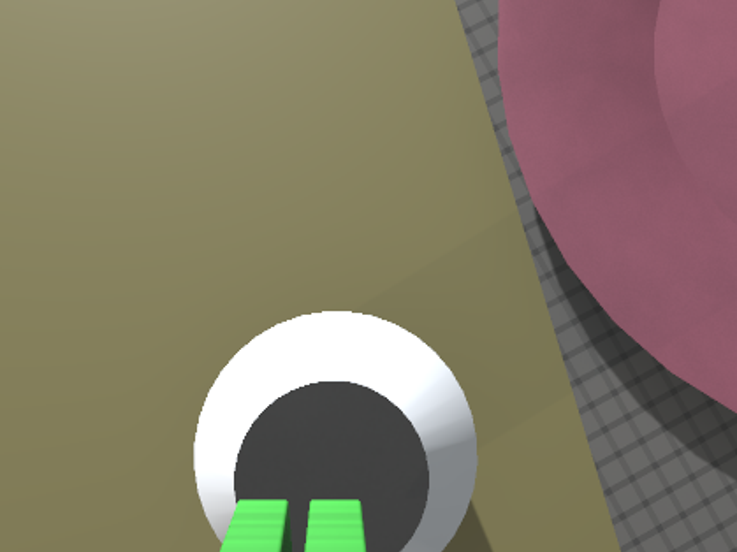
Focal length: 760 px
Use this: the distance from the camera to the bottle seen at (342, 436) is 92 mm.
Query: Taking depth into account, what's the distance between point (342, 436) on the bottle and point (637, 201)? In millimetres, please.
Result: 128
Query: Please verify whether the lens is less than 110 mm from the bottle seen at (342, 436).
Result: yes
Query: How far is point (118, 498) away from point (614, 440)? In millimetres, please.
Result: 124
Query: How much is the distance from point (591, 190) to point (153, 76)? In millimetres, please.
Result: 118
